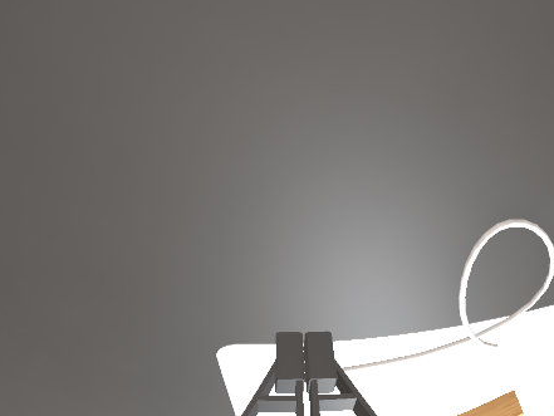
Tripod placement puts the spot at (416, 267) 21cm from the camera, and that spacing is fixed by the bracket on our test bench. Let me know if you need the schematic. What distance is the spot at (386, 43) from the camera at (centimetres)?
13.9cm

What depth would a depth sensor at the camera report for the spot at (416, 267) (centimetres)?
21cm

